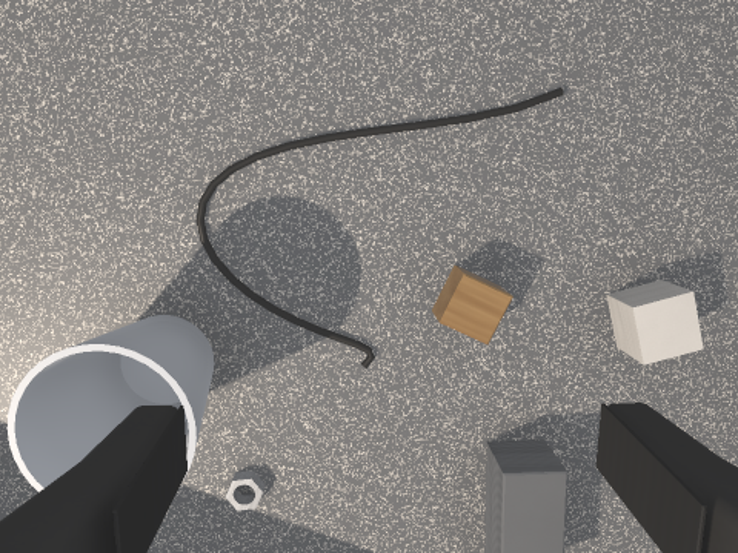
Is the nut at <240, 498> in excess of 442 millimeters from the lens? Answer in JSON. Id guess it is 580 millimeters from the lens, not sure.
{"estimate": false}
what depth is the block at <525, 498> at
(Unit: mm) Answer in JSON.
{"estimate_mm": 335}
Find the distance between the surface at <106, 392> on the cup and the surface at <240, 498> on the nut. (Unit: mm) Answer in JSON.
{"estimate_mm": 102}
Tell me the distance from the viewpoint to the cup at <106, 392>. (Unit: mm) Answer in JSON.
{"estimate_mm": 329}
